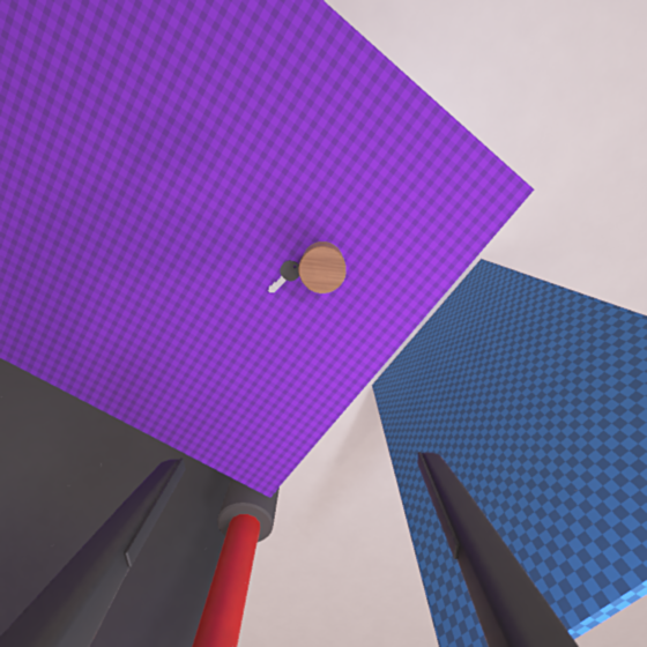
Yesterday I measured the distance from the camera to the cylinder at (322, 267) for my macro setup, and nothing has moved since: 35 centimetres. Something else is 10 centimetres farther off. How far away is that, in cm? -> 45 centimetres
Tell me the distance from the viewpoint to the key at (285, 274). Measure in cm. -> 40 centimetres
